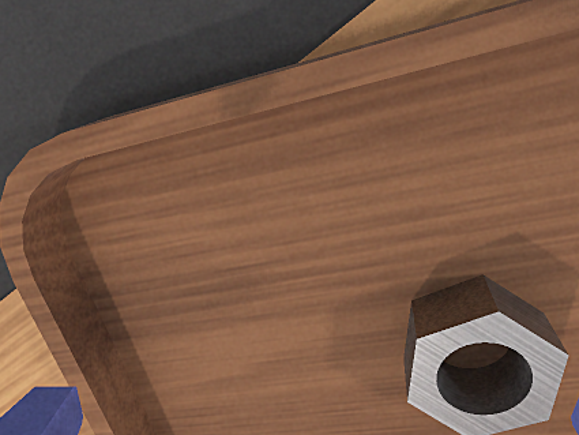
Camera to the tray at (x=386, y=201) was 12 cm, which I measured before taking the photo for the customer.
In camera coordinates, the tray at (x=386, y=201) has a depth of 12 cm.
